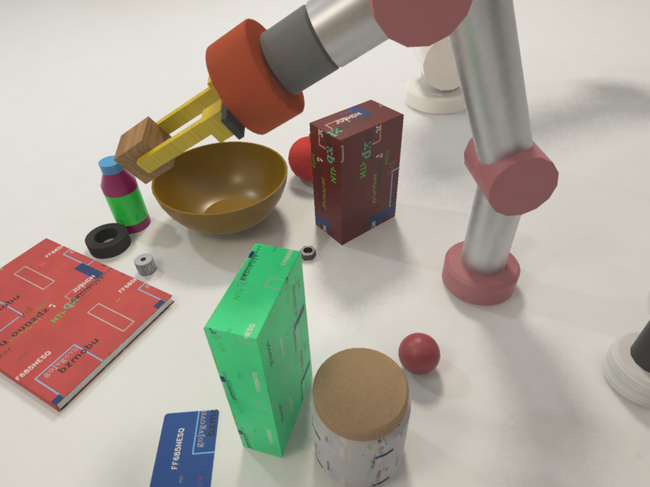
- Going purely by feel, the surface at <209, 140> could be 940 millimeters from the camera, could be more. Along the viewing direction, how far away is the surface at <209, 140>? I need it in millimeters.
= 875
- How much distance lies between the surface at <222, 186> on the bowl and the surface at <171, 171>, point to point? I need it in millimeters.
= 83
